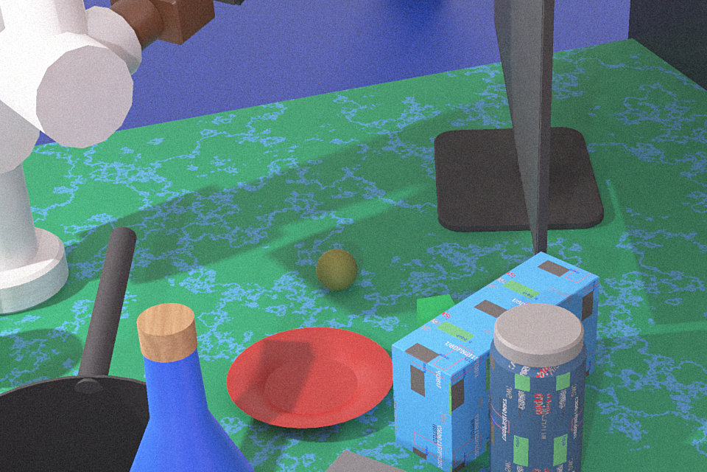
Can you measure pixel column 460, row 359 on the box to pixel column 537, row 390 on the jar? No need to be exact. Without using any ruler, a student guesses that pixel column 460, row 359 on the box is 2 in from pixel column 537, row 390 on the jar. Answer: About 3 in apart.
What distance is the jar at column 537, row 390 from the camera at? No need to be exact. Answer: Maybe 37 in.
